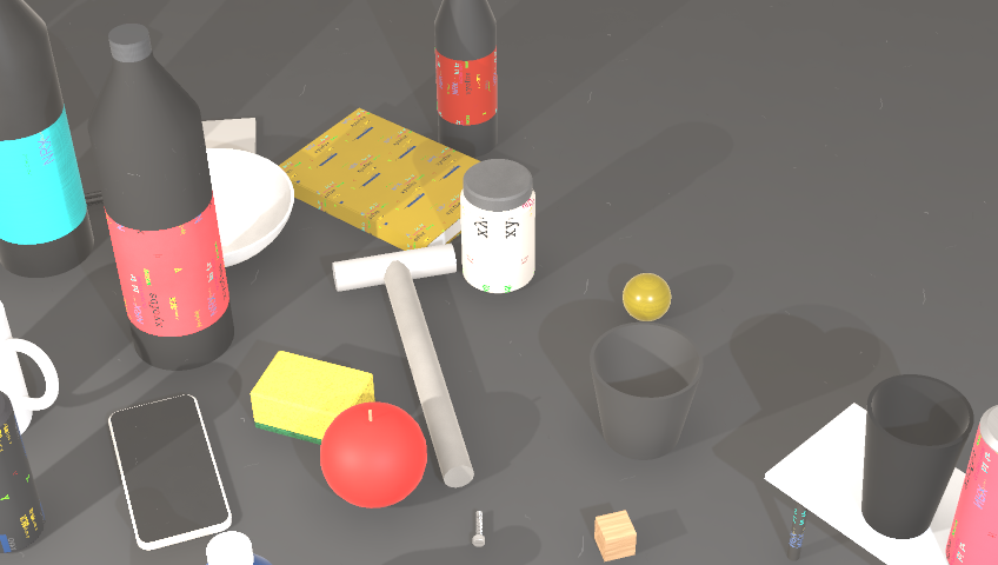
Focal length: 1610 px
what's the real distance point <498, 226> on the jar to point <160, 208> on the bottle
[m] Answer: ~0.3 meters.
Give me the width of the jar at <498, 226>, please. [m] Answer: ~0.06 meters.
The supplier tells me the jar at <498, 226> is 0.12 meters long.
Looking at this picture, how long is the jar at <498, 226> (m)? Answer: 0.12 meters.
